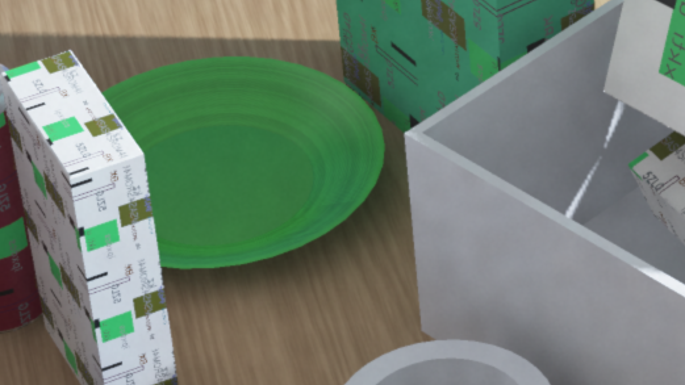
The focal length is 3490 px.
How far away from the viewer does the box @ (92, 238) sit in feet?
5.1 feet
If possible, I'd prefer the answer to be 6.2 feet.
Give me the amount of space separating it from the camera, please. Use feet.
5.1 feet
